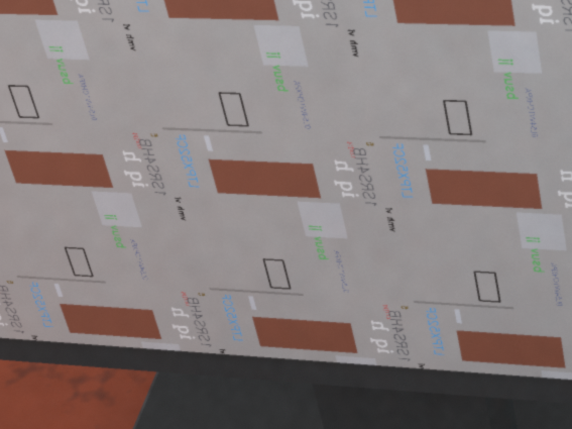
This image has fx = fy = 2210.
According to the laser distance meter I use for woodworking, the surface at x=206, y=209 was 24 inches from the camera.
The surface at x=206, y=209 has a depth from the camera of 24 inches.
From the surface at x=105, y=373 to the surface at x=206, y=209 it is 7.1 inches.
